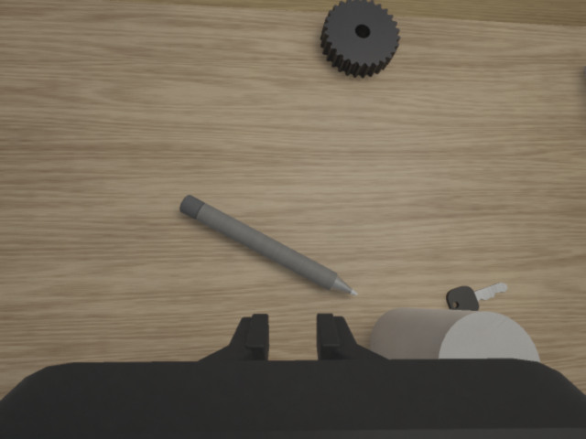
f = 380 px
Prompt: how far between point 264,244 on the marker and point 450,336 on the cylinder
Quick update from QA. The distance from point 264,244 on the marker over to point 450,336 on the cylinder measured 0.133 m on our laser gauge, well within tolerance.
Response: 0.133 m

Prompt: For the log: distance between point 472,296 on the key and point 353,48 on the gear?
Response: roughly 0.215 m

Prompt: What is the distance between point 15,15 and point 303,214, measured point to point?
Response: roughly 0.27 m

